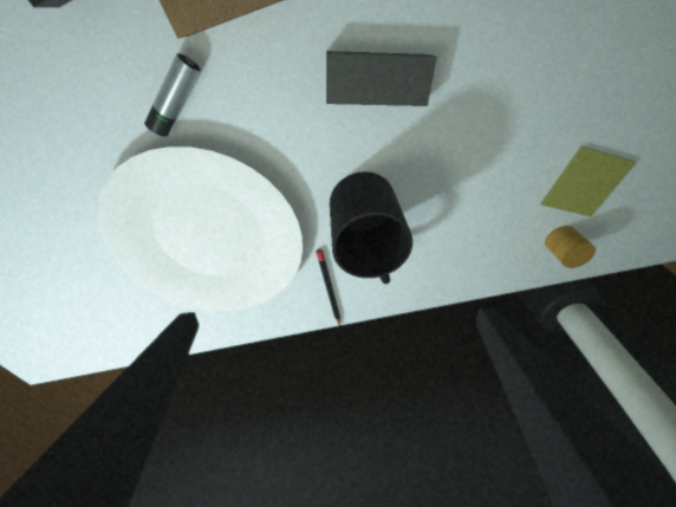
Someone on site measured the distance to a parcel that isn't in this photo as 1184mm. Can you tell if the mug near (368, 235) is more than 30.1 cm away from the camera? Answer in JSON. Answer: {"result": true}
